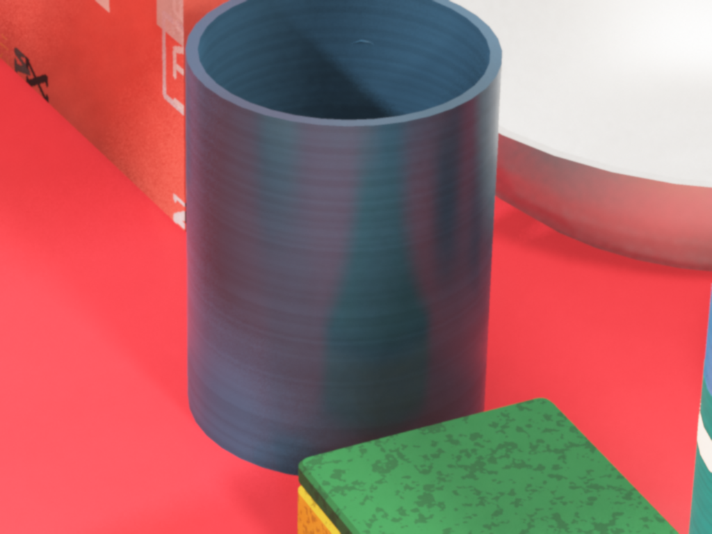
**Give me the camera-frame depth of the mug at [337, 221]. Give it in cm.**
77.3cm

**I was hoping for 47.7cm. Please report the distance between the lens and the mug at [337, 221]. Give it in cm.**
77.3cm

